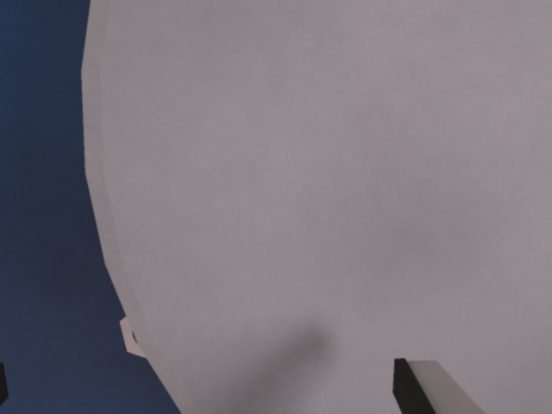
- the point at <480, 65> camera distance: 11 centimetres.
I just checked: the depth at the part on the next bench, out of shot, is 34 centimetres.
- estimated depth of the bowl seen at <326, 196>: 11 centimetres.
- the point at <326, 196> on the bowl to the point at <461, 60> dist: 5 centimetres.
